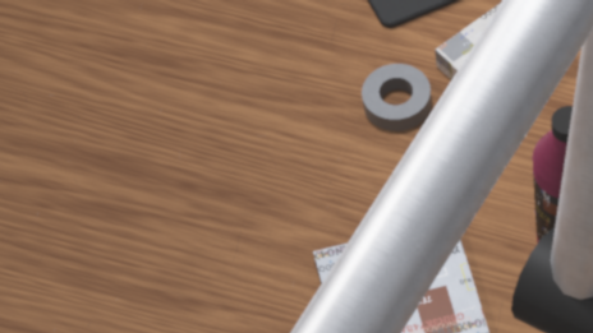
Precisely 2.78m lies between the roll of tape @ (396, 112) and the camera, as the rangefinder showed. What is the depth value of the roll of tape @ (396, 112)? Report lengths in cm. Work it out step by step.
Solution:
Depth ≈ 278.0 cm (your figure)
No estimate is needed, so the answer is 278.0 cm.
